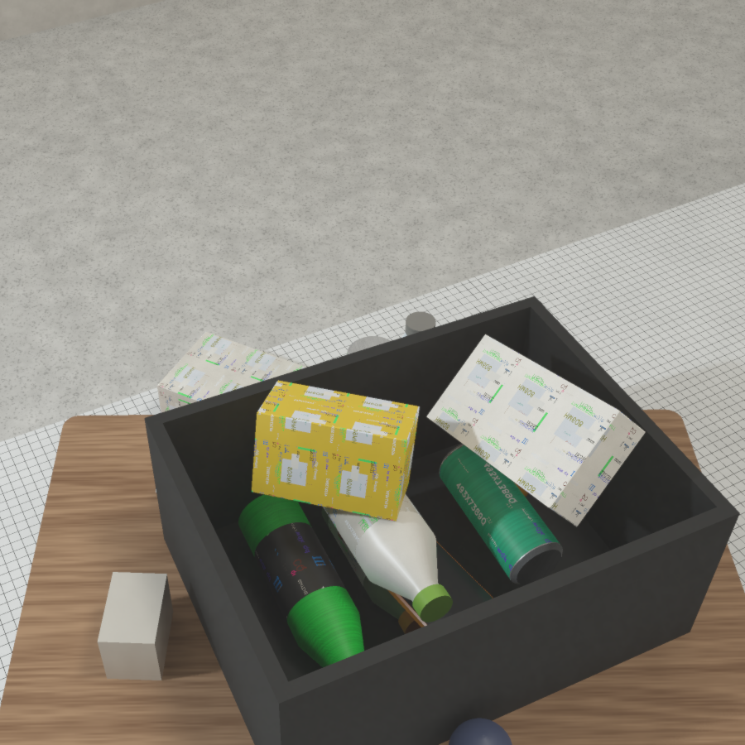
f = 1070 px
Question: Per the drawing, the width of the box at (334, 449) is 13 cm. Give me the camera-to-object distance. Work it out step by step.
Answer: Physical size = 13.0 cm (your figure)
Edge pixels: (255, 435), (410, 464)
Size in pixels = √((410 − 255)² + (464 − 435)²) = 158 px
Depth = focal length × physical size ÷ size in pixels = 1070 × 13.0 ÷ 158 = 88.0 cm
